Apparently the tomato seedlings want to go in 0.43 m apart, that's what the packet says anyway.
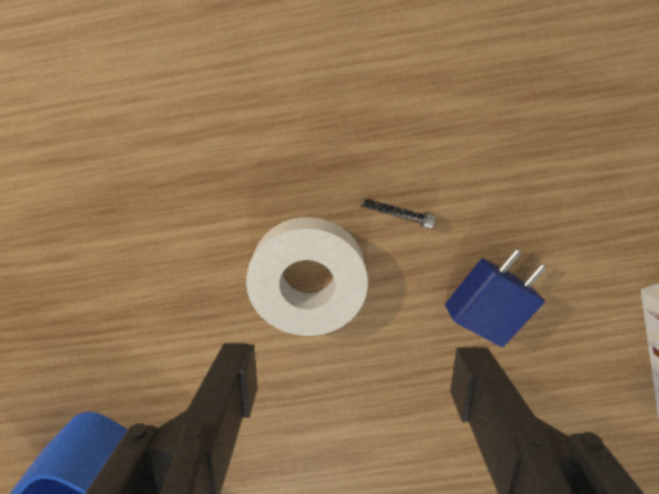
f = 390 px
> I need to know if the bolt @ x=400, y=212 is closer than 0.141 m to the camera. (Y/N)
N
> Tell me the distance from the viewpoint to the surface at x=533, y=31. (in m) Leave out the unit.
0.19
